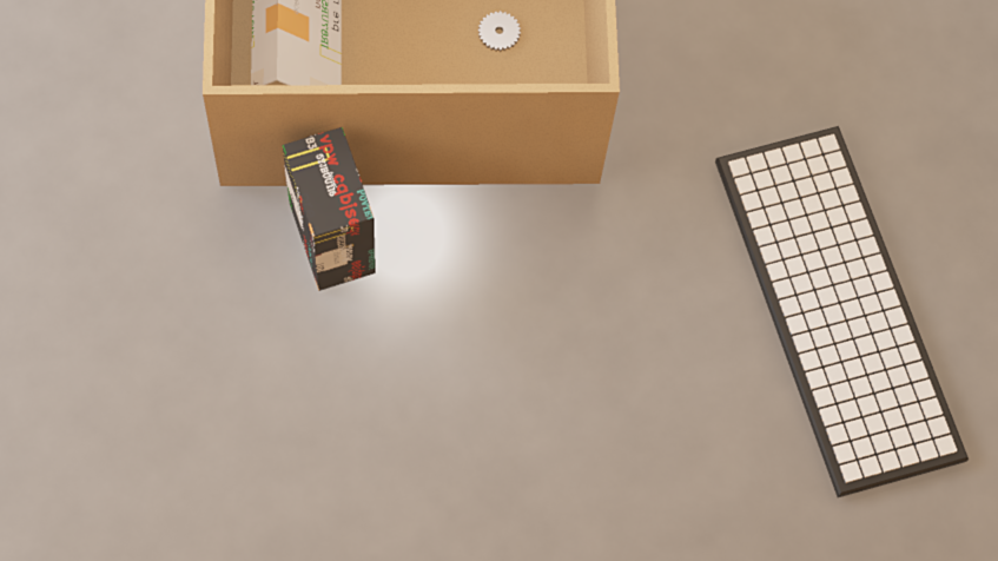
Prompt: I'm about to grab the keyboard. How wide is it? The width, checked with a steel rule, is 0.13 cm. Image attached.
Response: Roughly 0.13 m. The 0.13 cm figure must have the wrong number or unit.

